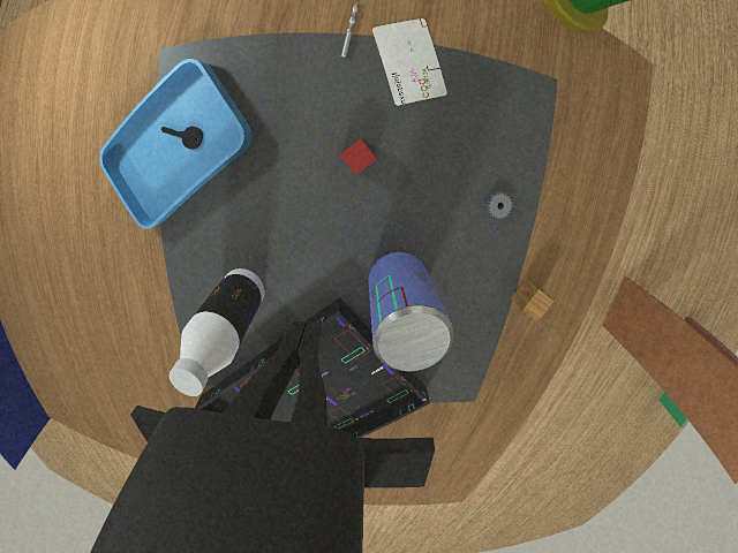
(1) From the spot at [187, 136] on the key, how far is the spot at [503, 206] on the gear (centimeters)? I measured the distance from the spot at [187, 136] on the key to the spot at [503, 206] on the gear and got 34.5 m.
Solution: I think there's been a mix-up: it looks like 34.5 centimetres, not 34.5 m.
